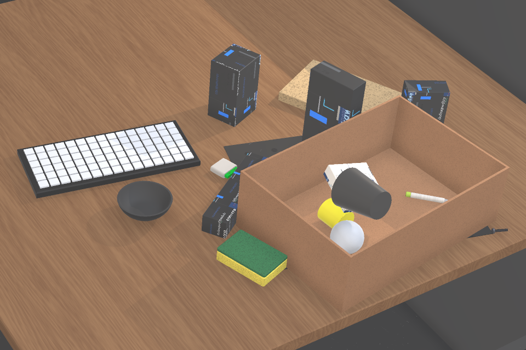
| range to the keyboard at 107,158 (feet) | 7 |
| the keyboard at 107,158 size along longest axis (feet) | 1 |
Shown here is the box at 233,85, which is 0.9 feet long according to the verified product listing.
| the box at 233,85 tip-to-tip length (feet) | 0.9 |
